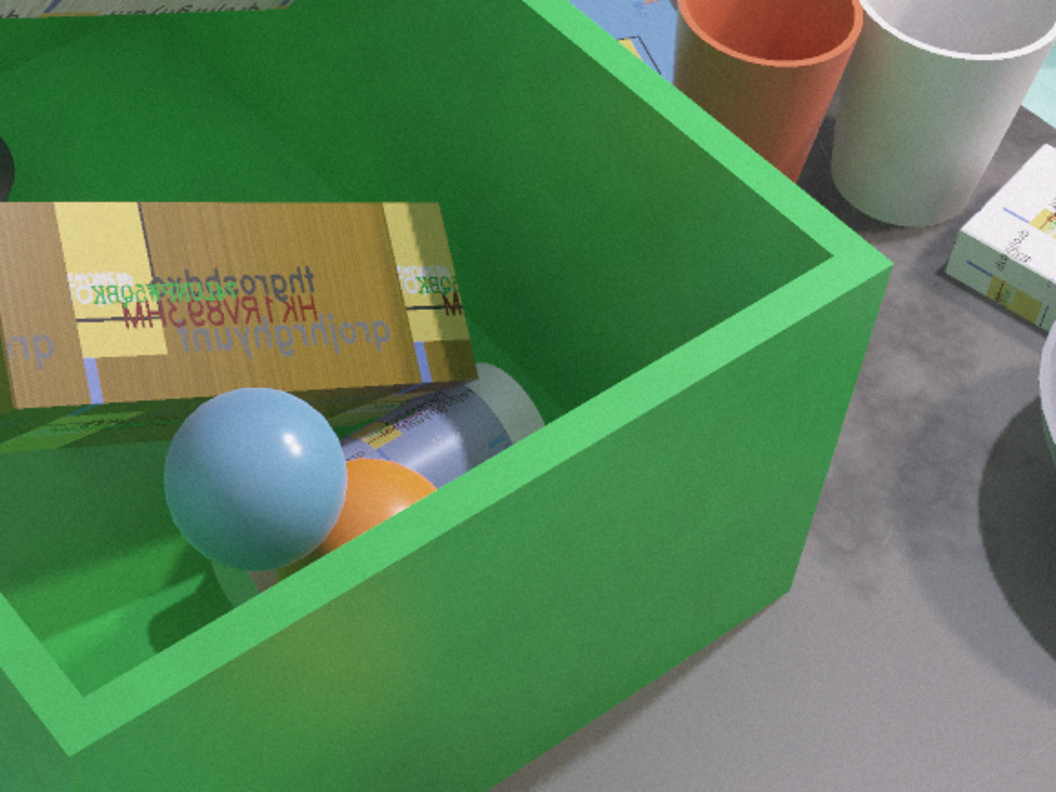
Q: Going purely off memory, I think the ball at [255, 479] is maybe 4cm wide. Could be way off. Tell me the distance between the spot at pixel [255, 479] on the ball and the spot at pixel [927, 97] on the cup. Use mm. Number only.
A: 354
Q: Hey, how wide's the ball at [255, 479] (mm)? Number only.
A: 55
